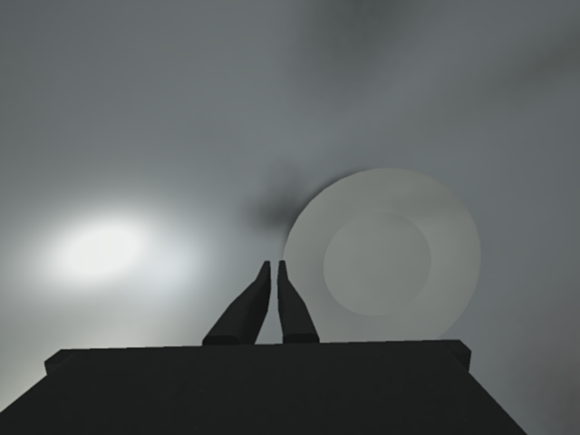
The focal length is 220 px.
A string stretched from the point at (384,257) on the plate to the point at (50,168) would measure 0.339 m.
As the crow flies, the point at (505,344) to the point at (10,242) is 0.541 m.
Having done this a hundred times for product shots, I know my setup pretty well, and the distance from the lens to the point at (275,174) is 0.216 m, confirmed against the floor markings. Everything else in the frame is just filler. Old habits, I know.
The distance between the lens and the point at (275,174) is 0.216 m.
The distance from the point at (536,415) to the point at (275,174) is 0.427 m.
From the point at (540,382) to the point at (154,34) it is 0.552 m.
